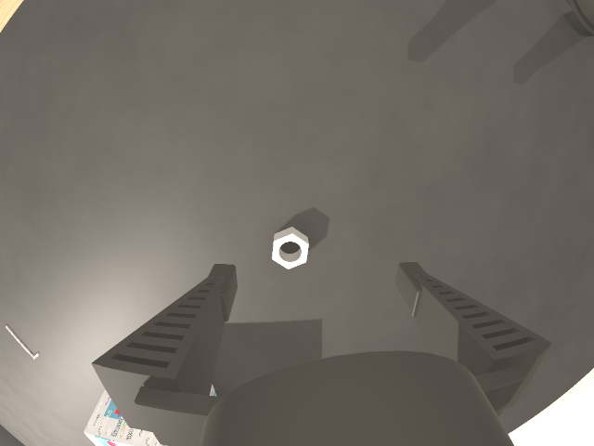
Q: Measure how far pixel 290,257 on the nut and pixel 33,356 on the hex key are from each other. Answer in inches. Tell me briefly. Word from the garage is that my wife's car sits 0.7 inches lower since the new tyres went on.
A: 16.6 inches
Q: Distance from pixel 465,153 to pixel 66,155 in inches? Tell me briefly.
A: 13 inches or so.
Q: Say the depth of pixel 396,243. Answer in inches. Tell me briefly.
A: The depth is 9.1 inches.
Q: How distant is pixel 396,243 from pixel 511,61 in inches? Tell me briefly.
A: I get 7.5 inches.
